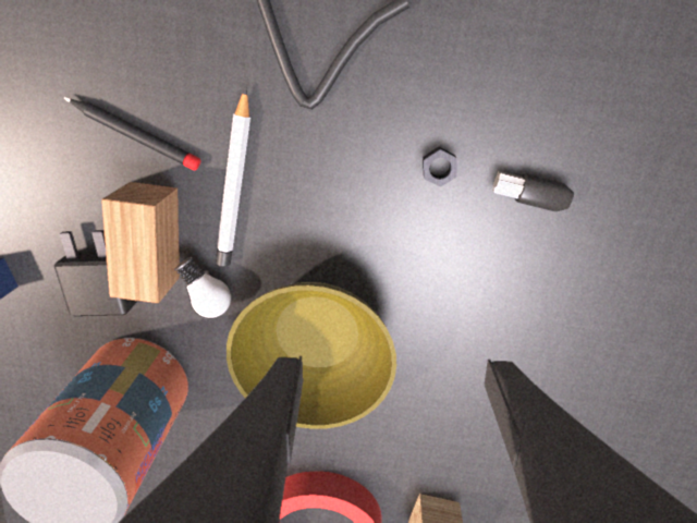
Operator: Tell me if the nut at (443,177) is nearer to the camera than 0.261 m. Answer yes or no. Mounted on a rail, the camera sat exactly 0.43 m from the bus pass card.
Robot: No.
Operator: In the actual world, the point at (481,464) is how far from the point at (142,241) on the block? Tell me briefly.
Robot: That's roughly 0.302 m.
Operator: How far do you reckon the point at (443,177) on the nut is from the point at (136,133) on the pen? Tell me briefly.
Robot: My estimate is 0.185 m.
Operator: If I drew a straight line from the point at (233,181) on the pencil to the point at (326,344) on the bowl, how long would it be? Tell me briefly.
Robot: 0.131 m
